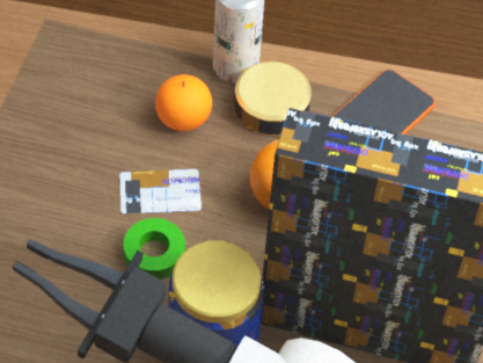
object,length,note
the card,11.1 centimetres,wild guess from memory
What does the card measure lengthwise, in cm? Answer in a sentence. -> That's around 8.4 cm.
